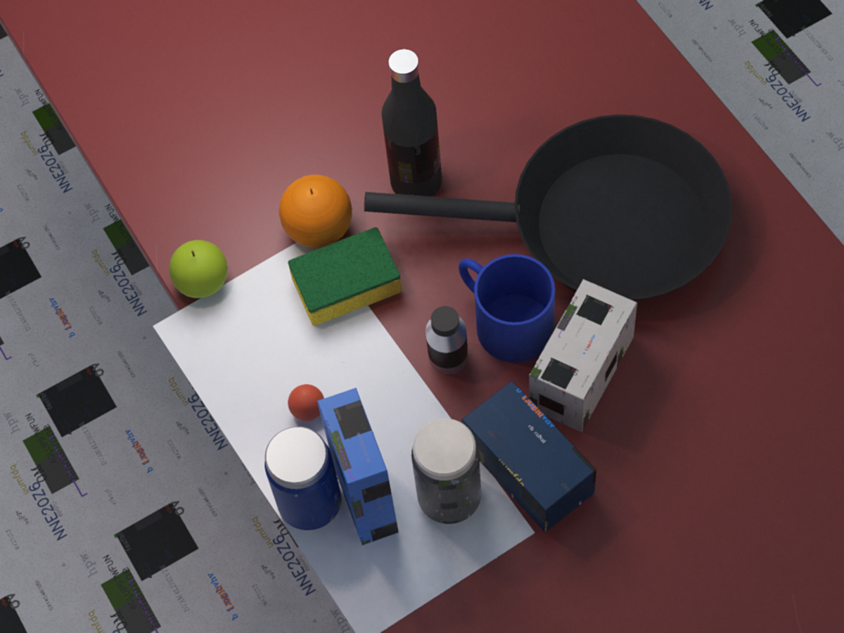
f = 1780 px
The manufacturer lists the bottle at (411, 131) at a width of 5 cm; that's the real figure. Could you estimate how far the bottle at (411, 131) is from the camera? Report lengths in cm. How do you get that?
True size = 5.0 cm (given)
Edge pixels: (383, 126), (437, 121)
Size in the image = sqrt((437 - 383)^2 + (126 - 121)^2) = 54 px
Distance from the camera = focal length * true size / size in the image = 1780 * 5.0 / 54 = 164.8 cm
